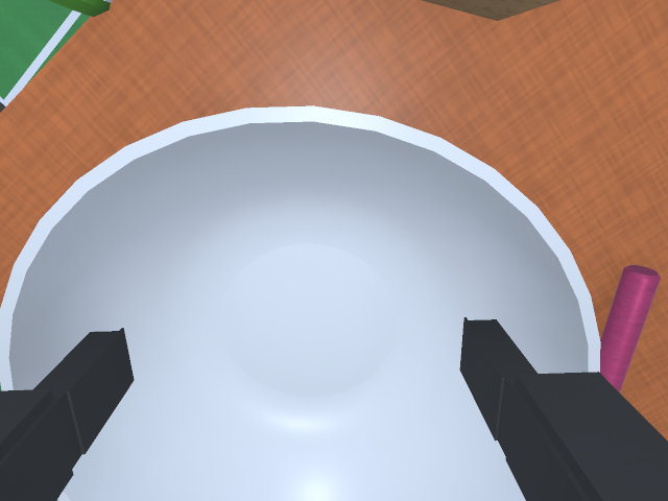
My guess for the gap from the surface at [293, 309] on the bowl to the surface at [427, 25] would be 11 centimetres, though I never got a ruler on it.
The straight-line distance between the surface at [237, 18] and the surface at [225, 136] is 5 centimetres.
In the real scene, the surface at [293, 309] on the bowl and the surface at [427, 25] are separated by 9.8 centimetres, point to point.
